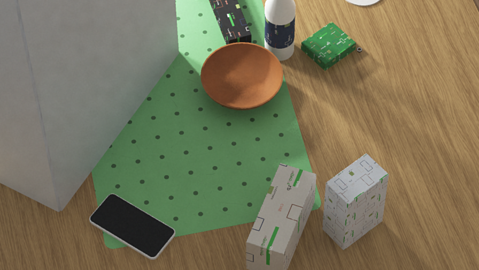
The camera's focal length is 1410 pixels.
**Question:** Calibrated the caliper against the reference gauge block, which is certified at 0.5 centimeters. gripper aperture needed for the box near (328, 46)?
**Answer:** 9 centimeters

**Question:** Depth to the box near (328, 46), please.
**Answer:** 286 centimeters

